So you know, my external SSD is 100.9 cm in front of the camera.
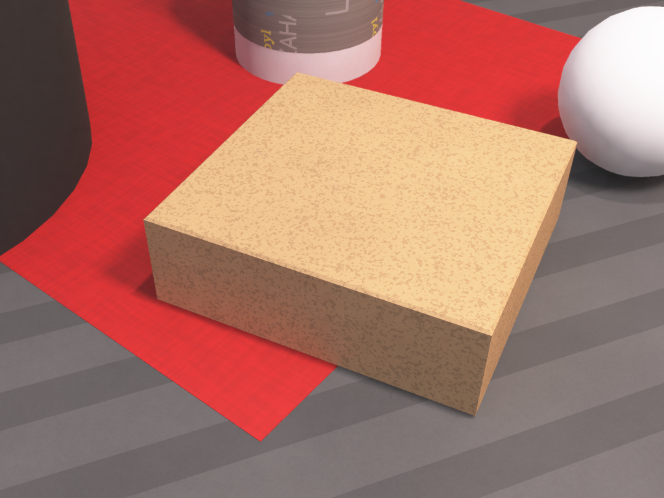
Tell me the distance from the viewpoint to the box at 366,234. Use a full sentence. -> The camera is separated from the box at 366,234 by 21.4 cm.
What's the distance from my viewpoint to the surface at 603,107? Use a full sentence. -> The distance from the camera to the surface at 603,107 is 25.9 cm.
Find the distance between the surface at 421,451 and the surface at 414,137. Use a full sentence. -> Going straight from the surface at 421,451 to the surface at 414,137 covers 9.7 cm.
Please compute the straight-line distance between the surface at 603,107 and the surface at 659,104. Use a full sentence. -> The vector from the surface at 603,107 to the surface at 659,104 has a length of 1.7 cm.
